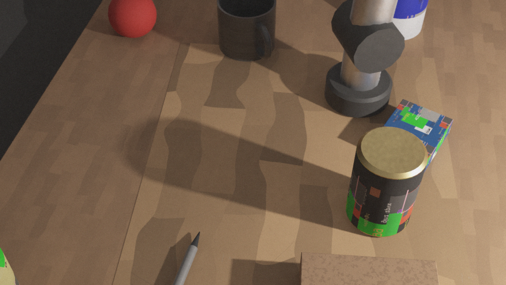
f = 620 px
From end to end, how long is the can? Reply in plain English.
close to 4.9 in

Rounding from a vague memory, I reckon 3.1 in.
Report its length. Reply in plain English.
It measures roughly 4.9 in.

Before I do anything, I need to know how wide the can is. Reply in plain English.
About 2.8 in.

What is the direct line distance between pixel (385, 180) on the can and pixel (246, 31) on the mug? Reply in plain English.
Close to 13.6 in.

